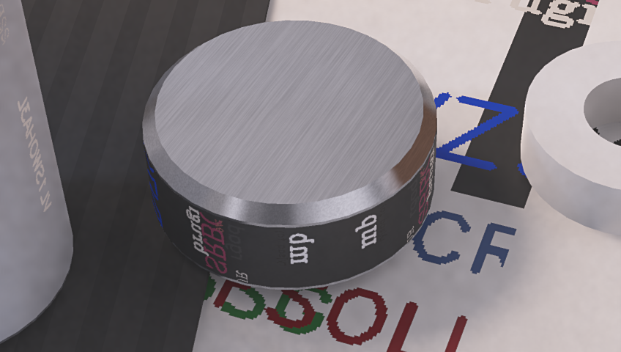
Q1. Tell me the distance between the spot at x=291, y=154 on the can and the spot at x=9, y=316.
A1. 8.8 cm

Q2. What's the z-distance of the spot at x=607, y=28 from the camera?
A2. 47.9 cm

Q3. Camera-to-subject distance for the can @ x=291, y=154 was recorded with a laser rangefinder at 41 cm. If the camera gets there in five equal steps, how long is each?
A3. 8.2 cm

